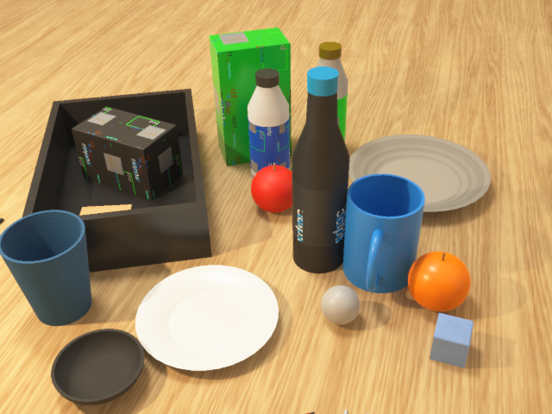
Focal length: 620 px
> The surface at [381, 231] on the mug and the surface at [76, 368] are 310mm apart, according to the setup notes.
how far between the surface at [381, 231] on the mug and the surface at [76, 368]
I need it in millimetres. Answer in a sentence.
The answer is 310mm.
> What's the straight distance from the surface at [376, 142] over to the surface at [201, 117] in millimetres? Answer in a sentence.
It comes to 279mm.
